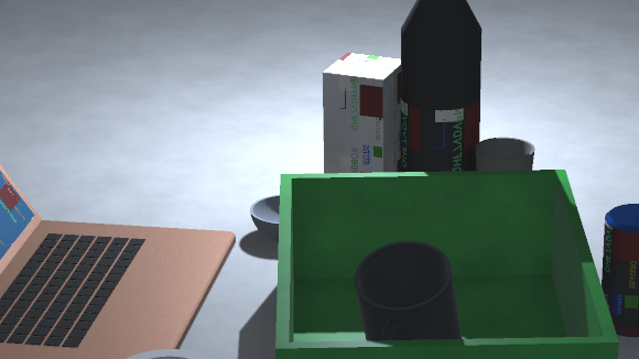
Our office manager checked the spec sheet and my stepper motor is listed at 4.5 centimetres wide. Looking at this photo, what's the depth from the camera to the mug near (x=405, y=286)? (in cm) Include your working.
Real size ~ 8.6 cm
Edges: (358, 300), (453, 286)
Size in pixels = sqrt((453 - 358)**2 + (300 - 286)**2) = 96 px
Focal length ~ 2010 px
Depth = focal length * real size / size in pixels = 2010 * 8.6 / 96 = 180.1 cm
